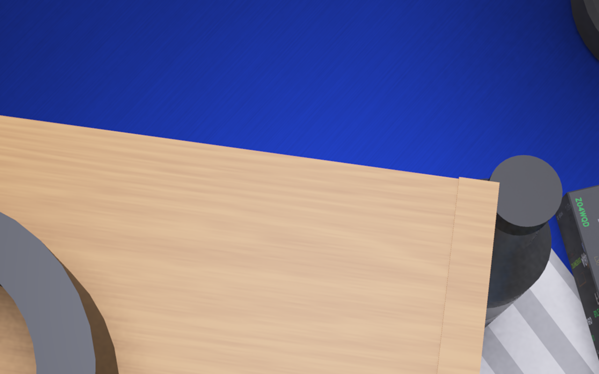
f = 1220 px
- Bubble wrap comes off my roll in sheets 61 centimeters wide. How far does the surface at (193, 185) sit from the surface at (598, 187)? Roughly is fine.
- 36 centimeters
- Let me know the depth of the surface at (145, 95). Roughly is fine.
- 75 centimeters
